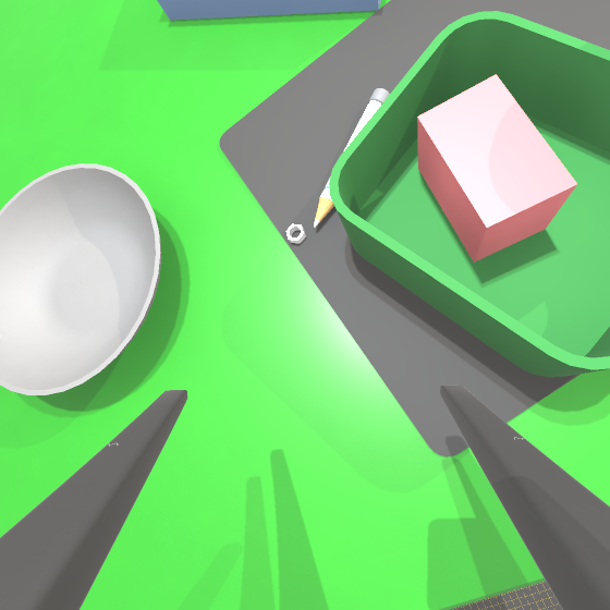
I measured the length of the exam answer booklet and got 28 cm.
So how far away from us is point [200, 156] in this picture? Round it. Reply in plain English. 27 cm or so.
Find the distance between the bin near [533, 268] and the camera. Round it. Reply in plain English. It's about 20 cm away.
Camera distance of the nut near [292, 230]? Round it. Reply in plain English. Maybe 24 cm.
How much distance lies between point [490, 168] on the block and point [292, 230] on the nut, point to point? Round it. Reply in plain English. Looks like 11 cm.
